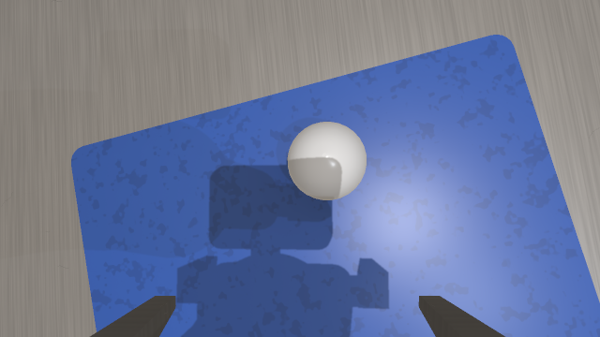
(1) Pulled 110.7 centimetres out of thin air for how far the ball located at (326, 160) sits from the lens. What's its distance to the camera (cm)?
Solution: 18.6
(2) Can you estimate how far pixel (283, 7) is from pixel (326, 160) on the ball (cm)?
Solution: 11.7
